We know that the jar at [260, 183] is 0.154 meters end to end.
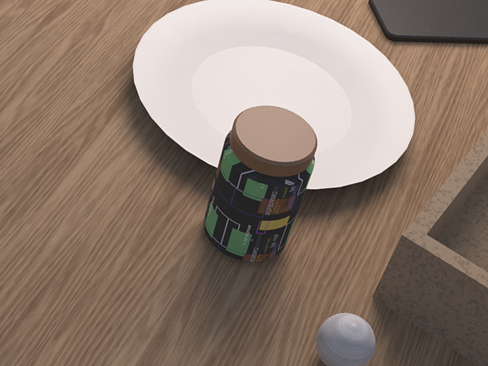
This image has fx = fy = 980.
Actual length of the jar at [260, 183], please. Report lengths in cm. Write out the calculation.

True size = 15.4 cm, as given
No estimate is needed, so the answer is 15.4 cm.
